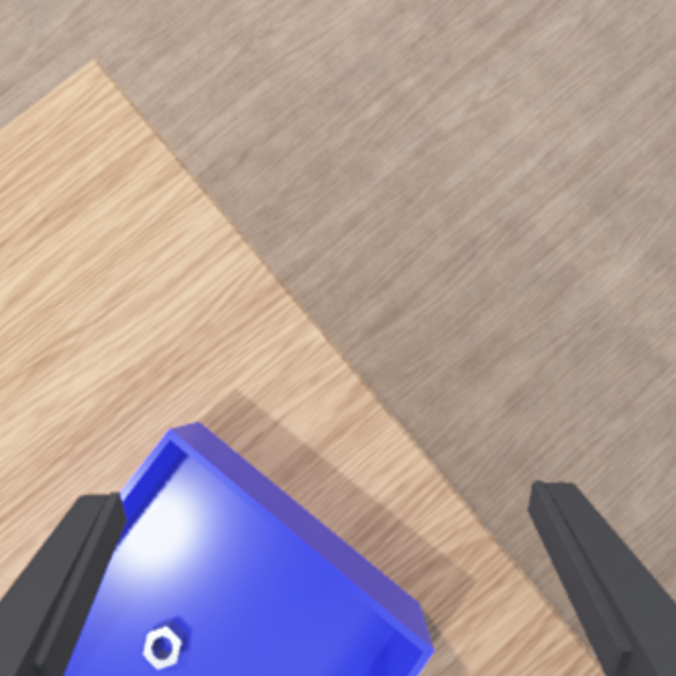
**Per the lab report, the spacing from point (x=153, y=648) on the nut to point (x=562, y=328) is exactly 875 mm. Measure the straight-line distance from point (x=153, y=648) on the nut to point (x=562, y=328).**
875 mm

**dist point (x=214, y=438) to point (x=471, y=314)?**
around 768 mm

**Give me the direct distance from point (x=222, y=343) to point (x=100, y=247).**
around 91 mm

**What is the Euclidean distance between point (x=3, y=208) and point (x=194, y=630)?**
around 253 mm

